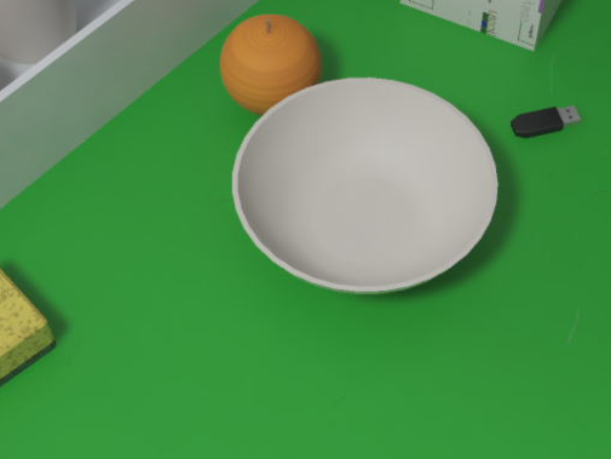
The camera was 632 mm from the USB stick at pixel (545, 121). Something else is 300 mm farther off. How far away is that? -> 932 mm
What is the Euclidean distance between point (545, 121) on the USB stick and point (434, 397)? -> 171 mm
